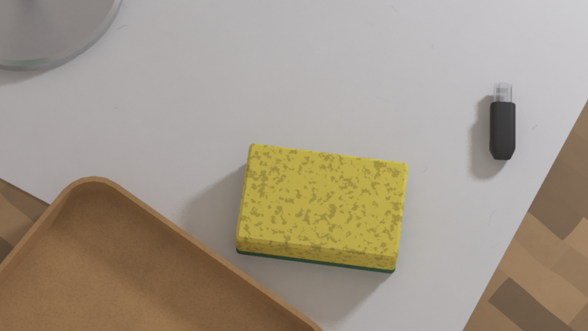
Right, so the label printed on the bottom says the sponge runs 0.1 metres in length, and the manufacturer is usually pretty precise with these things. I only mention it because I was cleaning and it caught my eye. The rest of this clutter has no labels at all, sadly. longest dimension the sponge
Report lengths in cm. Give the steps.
Physical span = 10.0 cm (as stated)
There's nothing to calculate: the length is 10.0 cm.
